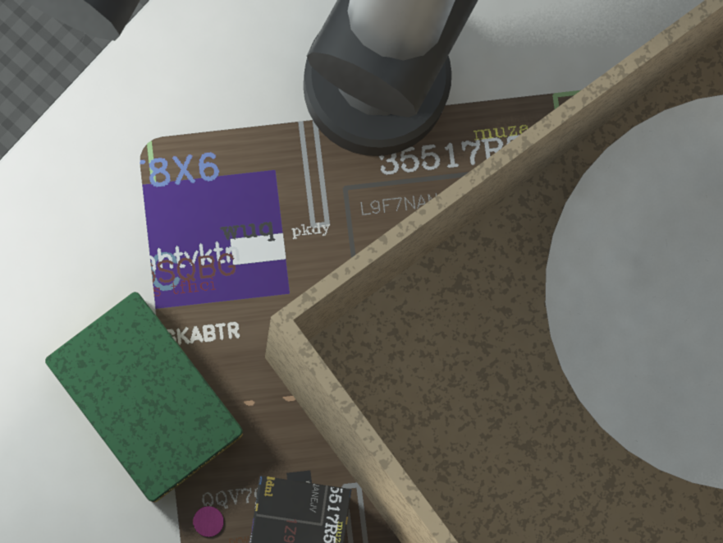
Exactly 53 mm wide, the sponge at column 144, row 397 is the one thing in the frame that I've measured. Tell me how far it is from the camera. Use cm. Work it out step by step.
True size ≈ 5.3 cm, as given
Opposite edges: (97, 432), (190, 362)
Size in pixels = √((190 - 97)² + (432 - 362)²) = 116 px
Focal length ≈ 1880 px
Distance = focal length · true size / size in pixels = 1880 · 5.3 / 116 = 85.9 cm
